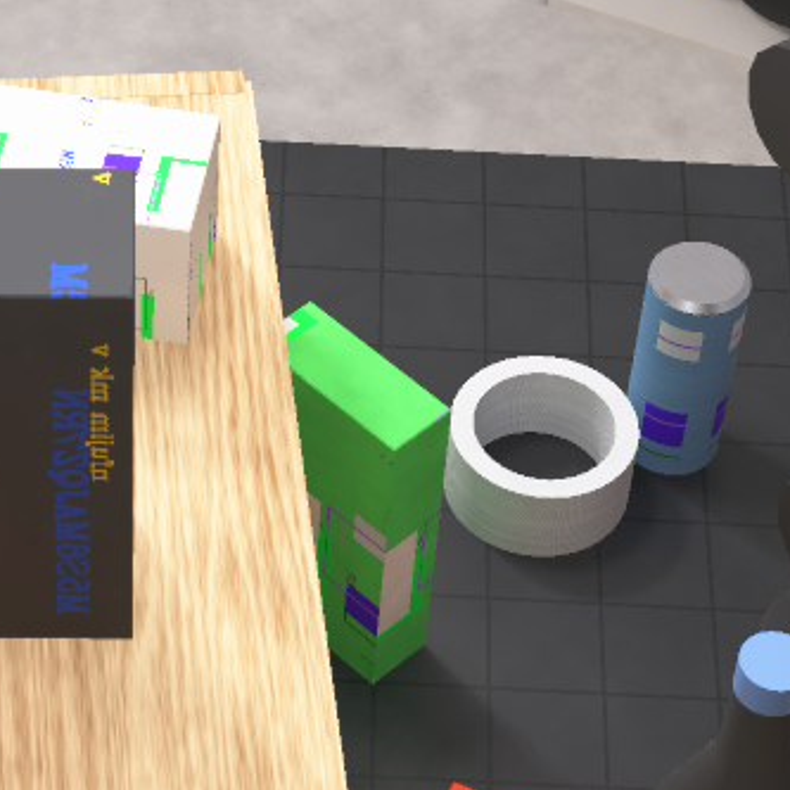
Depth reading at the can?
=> 169 cm
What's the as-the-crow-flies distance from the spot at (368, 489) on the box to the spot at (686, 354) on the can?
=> 22 cm
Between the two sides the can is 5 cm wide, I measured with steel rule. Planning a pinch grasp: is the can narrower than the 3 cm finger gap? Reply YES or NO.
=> NO
